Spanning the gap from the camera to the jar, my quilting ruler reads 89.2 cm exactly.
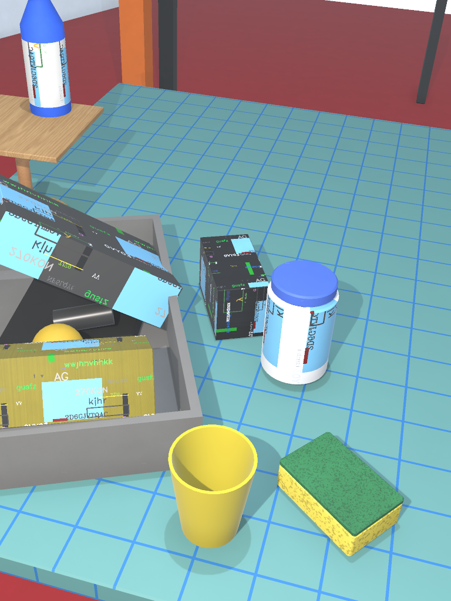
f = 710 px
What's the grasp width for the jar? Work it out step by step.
Distance ≈ 89.2 cm (given)
Opposite edges: (265, 319), (334, 325)
Apparent size = √((334 - 265)² + (325 - 319)²) = 69 px
True size = distance × apparent size / focal length = 89.2 × 69 / 710 = 8.7 cm
